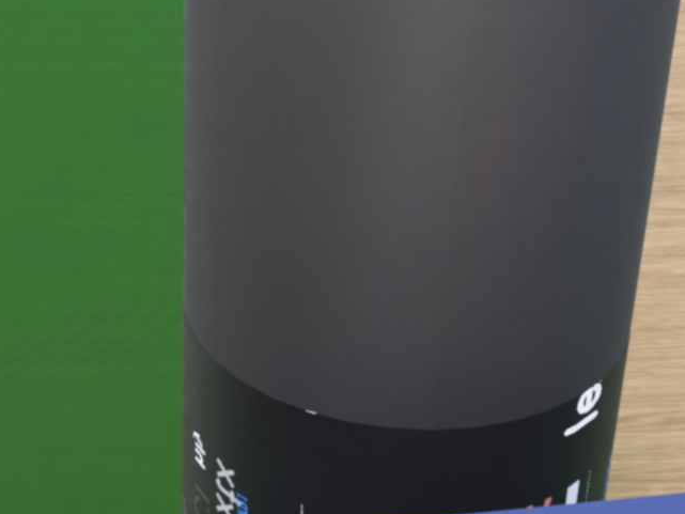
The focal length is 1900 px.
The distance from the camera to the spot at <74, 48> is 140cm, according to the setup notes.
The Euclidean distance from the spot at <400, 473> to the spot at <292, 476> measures 2cm.
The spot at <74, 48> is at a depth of 140cm.
